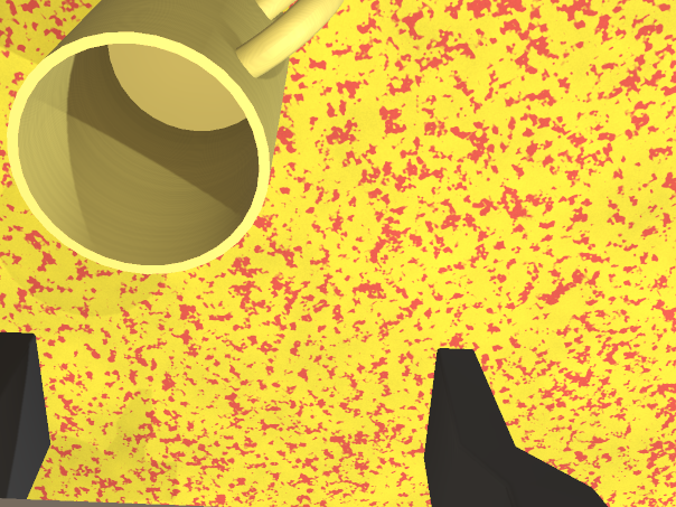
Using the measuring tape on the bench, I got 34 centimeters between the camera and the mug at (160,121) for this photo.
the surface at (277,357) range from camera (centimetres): 40.6
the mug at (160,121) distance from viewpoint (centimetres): 34
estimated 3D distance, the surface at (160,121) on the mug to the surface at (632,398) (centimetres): 26.1
